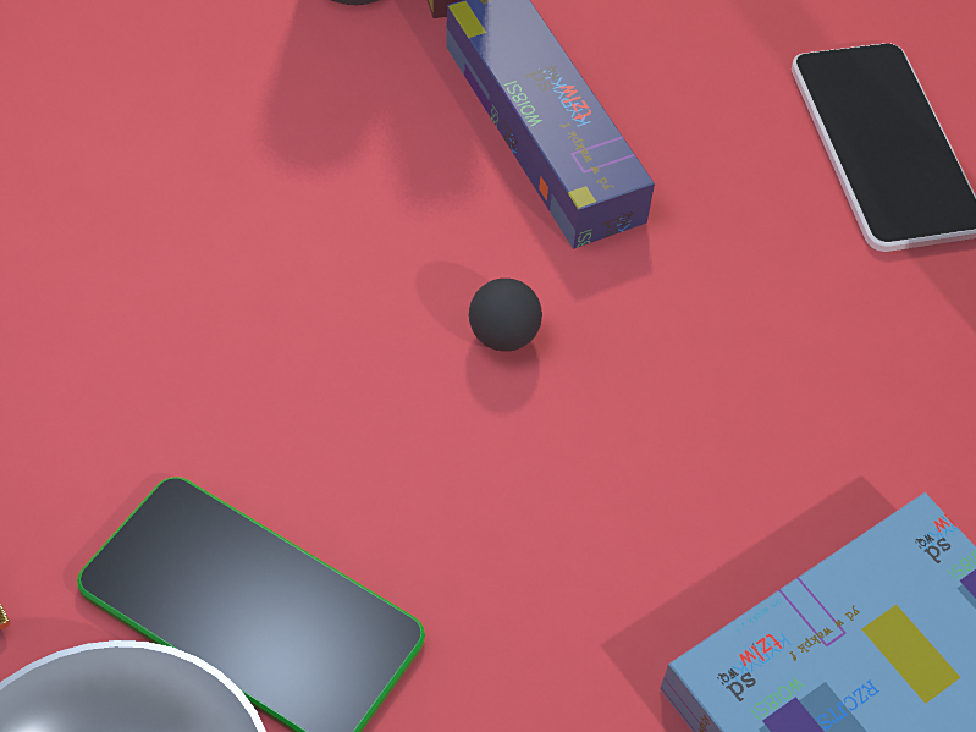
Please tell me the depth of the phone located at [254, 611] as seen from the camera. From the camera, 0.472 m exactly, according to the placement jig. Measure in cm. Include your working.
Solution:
Depth = 47.2 cm, as given
There's nothing to calculate: the depth is 47.2 cm.
